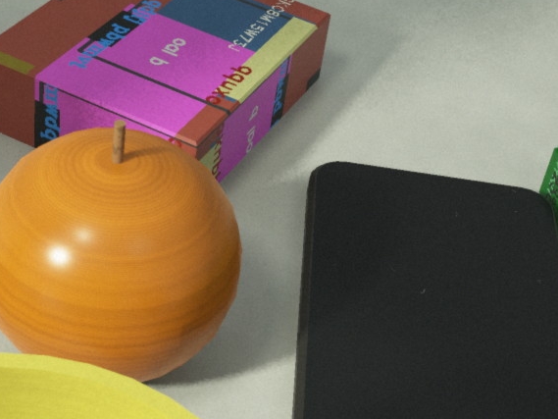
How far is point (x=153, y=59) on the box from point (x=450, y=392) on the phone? It's about 0.134 m.
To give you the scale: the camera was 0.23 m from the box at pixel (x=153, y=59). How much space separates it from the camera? That's 0.23 m.
